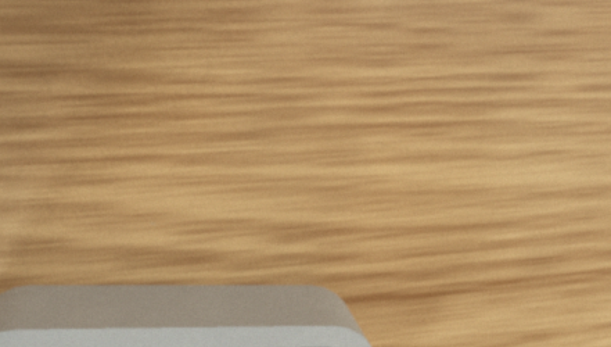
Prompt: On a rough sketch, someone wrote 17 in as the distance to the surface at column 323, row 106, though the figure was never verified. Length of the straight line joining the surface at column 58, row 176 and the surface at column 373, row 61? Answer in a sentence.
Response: A string stretched from the surface at column 58, row 176 to the surface at column 373, row 61 would measure 4 in.

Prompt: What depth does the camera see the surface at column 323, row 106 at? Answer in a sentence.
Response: The surface at column 323, row 106 has a depth from the camera of 10.1 in.

